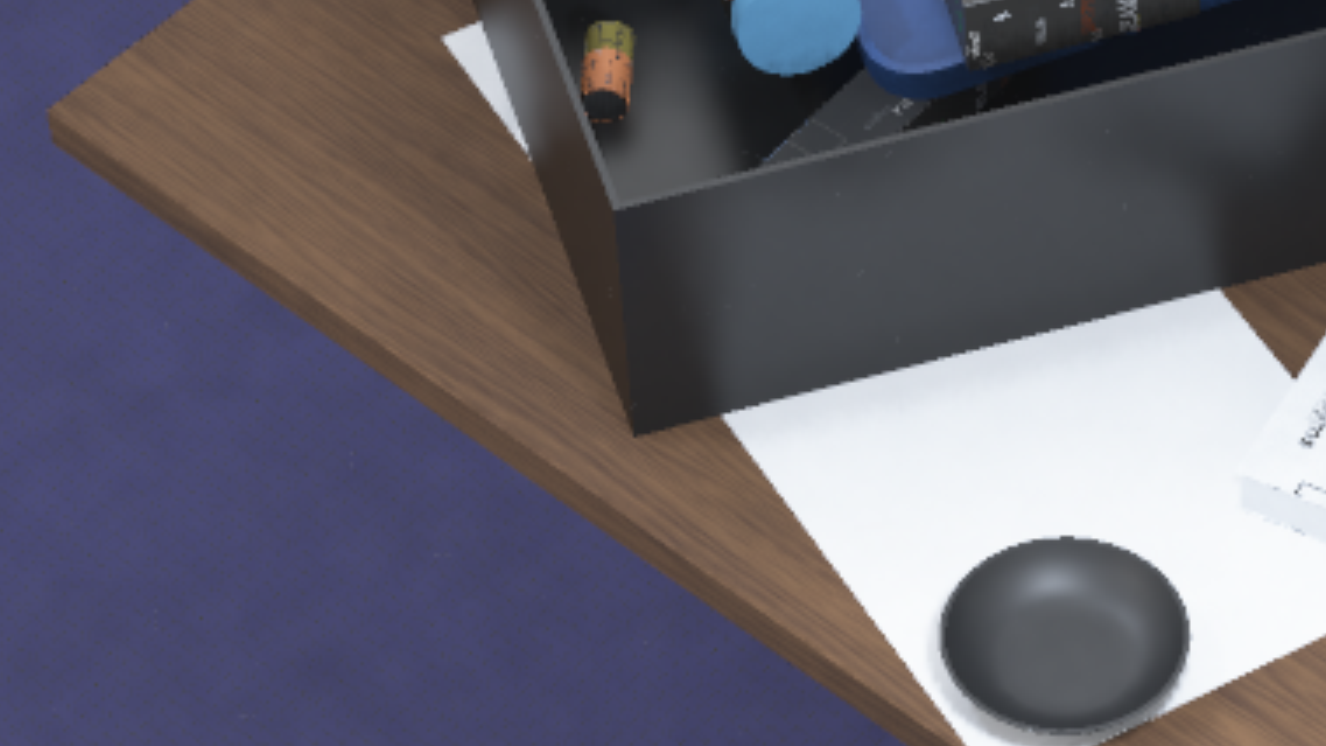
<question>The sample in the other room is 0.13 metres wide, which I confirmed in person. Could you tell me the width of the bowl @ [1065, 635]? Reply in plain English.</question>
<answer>I'd say 0.12 metres.</answer>
